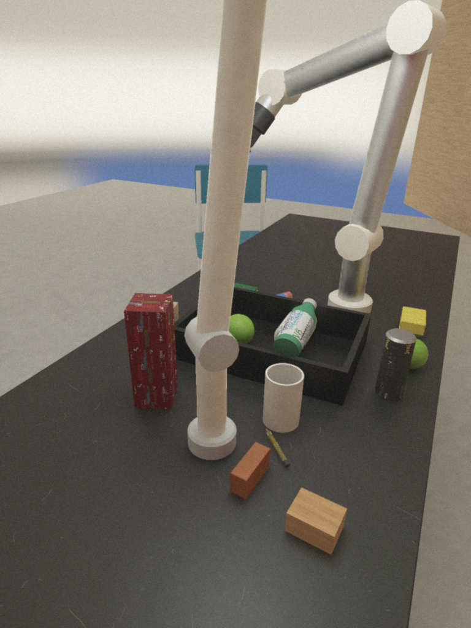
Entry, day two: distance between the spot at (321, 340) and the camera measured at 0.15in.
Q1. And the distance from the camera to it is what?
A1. 0.15in can't be right. It looks like about 40.7in.

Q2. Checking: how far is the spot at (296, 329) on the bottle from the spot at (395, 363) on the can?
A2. ~7.6in

